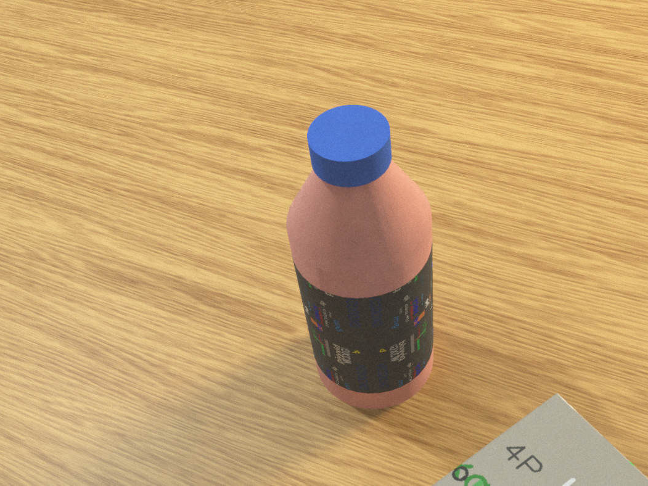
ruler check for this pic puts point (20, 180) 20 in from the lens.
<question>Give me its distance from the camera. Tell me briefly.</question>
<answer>The depth is 20 in.</answer>
